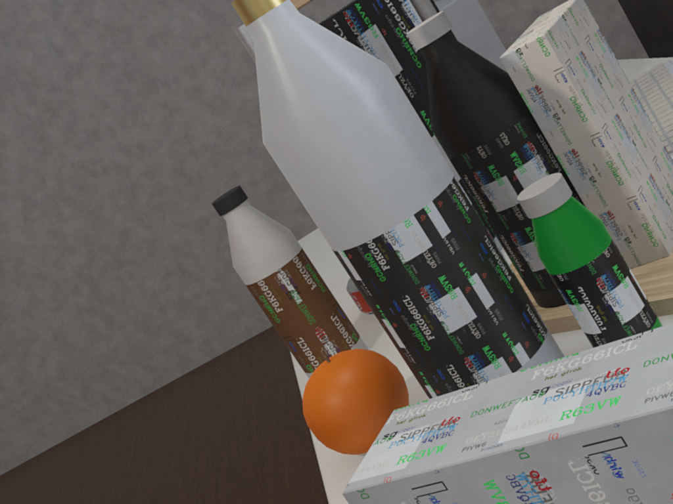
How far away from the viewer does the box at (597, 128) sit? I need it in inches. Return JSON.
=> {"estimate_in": 26.4}
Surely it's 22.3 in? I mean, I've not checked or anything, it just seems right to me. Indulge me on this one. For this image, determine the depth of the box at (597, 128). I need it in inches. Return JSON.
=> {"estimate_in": 26.4}
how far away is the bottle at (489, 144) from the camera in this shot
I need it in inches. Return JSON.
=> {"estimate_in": 27.1}
